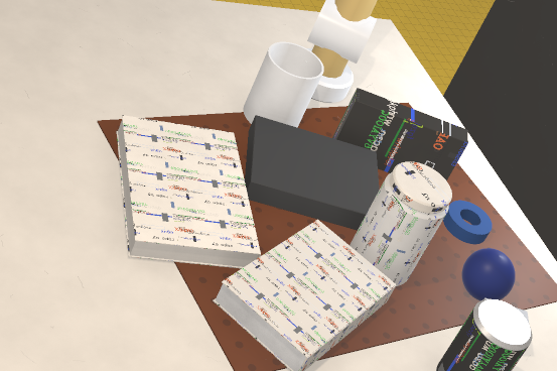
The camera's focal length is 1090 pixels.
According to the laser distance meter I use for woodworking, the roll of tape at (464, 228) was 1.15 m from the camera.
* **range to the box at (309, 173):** 1.1 m
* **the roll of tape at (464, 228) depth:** 1.15 m
